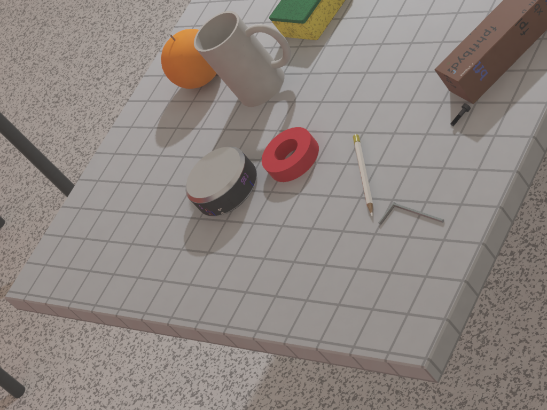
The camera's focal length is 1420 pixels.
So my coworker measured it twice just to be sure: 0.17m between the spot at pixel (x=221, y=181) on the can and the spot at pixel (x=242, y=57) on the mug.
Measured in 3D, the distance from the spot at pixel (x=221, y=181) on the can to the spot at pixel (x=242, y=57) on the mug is 0.17m.
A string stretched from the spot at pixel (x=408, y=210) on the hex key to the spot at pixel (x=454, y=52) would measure 0.2m.
